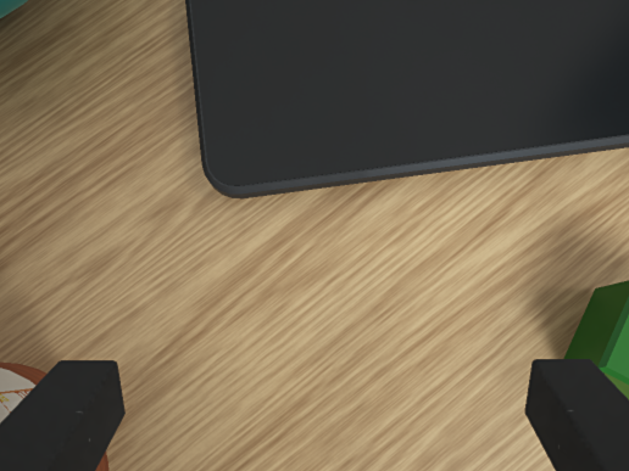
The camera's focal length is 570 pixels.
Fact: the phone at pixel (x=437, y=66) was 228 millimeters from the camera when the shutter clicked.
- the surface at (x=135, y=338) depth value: 221 millimeters
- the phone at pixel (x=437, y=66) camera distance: 228 millimeters
